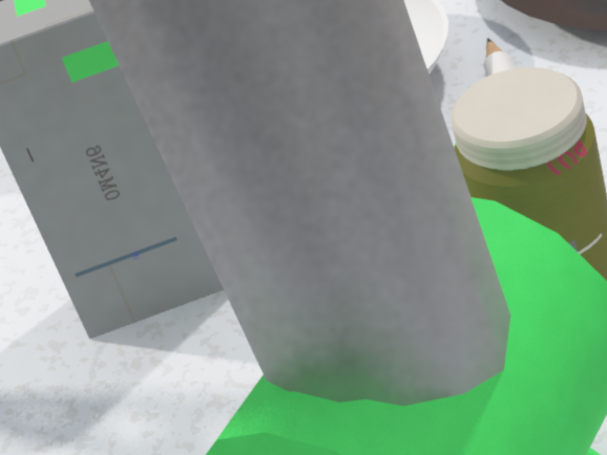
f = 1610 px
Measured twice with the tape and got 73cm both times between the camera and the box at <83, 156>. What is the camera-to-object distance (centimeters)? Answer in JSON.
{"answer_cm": 73}
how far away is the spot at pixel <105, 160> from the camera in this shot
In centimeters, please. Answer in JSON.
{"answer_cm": 73.4}
